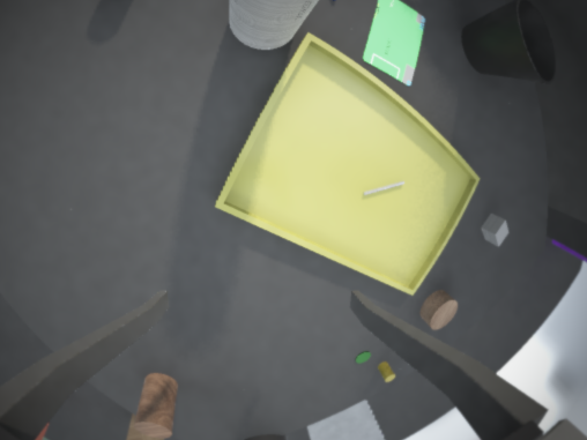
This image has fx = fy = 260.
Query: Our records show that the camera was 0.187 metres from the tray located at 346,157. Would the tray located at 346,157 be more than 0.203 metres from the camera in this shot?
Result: No
